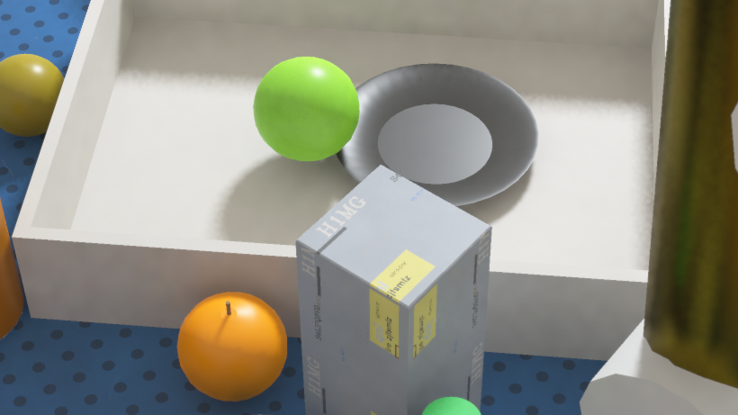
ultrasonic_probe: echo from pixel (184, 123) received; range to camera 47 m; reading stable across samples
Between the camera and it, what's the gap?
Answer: Roughly 46.7 inches. The 47 m figure must have the wrong number or unit.
